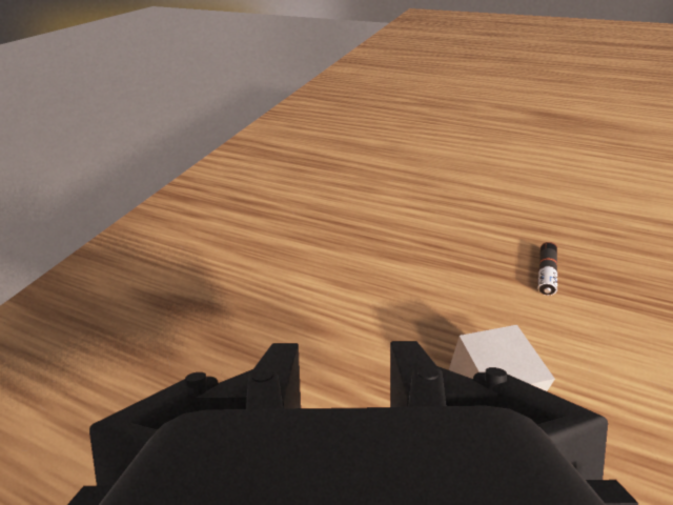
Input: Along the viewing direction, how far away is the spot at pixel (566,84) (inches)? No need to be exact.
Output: 21 inches
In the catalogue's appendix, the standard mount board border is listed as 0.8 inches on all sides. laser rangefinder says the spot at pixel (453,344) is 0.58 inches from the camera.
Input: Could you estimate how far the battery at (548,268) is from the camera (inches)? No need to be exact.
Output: 10 inches
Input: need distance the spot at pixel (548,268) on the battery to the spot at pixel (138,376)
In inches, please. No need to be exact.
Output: 10 inches
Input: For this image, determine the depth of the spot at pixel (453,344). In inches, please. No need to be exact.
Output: That 0.58 inches doesn't fit this picture. I'd estimate 9 inches.
